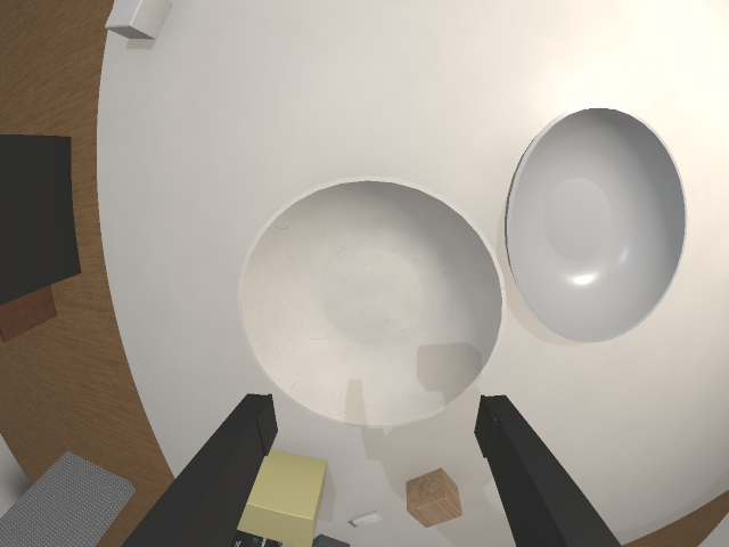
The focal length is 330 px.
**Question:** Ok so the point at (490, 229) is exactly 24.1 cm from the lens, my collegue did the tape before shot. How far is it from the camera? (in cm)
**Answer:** Depth: 24.1 cm.

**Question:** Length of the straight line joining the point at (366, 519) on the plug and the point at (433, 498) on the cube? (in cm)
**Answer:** I get 11.7 cm.

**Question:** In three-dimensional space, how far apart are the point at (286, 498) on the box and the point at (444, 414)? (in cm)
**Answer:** It comes to 17.2 cm.

